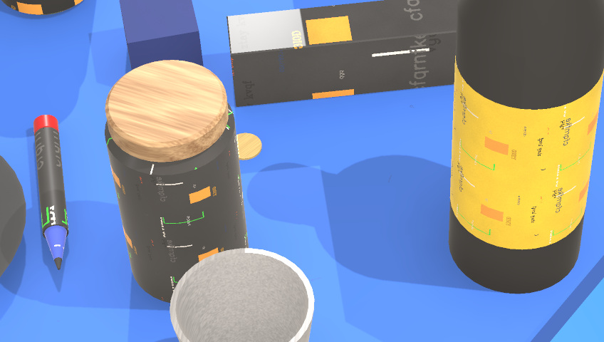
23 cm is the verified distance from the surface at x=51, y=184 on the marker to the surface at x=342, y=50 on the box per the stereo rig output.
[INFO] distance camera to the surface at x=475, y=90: 93.8 cm
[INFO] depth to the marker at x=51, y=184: 111.8 cm
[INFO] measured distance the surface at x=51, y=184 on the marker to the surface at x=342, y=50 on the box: 23 cm
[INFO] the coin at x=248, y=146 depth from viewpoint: 115.5 cm
